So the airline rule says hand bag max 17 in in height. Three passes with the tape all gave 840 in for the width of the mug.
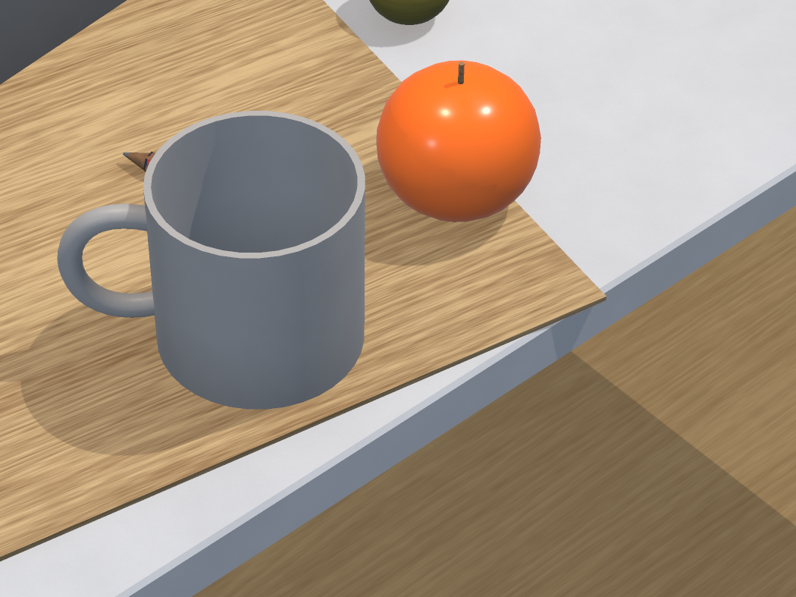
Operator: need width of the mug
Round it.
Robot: 840 in can't be right. It looks like about 5 in.
